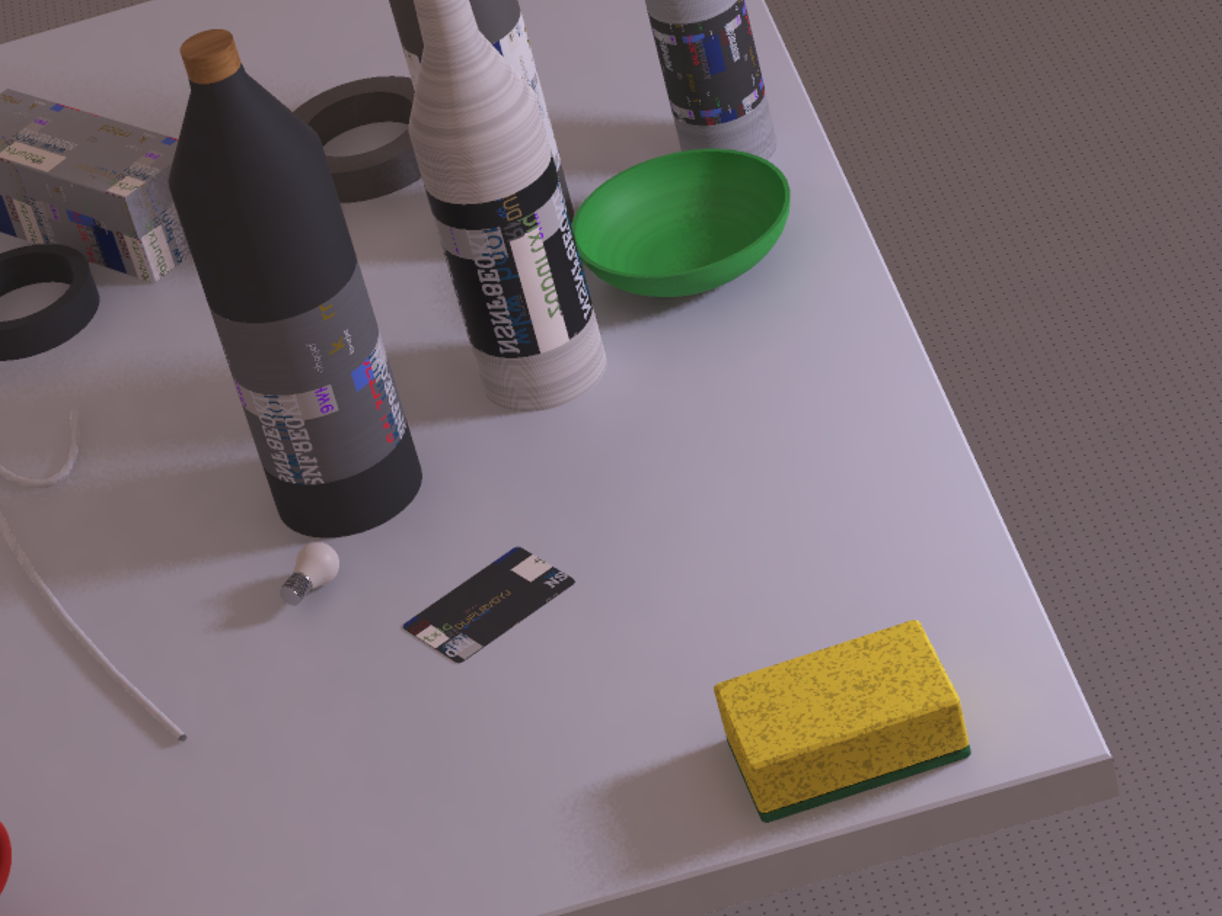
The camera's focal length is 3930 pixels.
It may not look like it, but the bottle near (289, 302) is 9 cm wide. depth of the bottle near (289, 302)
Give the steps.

True span = 9.0 cm (from the question)
Edges: (208, 306), (356, 257)
Span in pixels = √((356 - 208)² + (306 - 257)²) = 156 px
Distance = focal length · true span / span in pixels = 3930 · 9.0 / 156 = 226.7 cm
